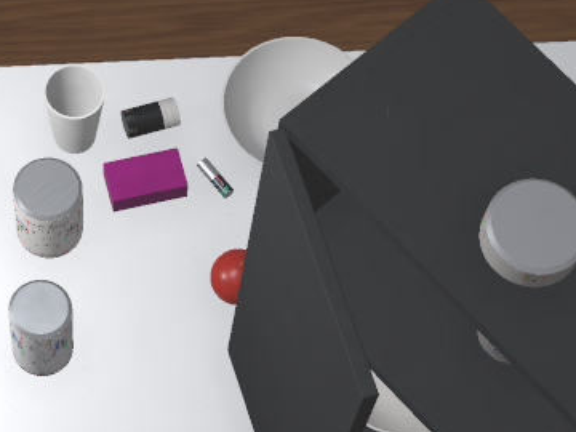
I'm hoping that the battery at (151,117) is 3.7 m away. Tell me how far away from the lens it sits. about 2.21 m
